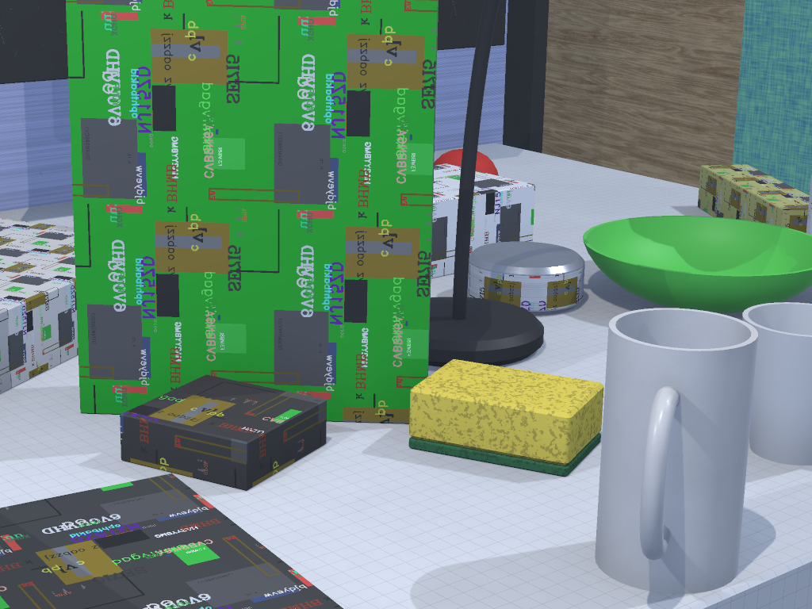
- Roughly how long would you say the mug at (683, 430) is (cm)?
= 13.1
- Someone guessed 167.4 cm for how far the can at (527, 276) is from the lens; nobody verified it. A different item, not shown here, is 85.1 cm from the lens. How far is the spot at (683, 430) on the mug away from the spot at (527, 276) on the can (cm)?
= 43.7
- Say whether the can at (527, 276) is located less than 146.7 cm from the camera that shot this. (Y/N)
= Y
